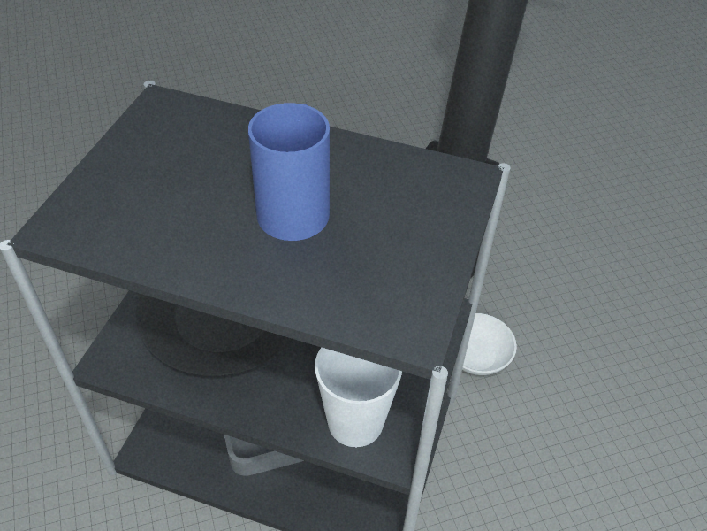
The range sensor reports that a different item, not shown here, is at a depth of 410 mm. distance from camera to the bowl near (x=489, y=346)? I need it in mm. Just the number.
1210
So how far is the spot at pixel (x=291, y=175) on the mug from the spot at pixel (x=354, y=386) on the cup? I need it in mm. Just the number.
291
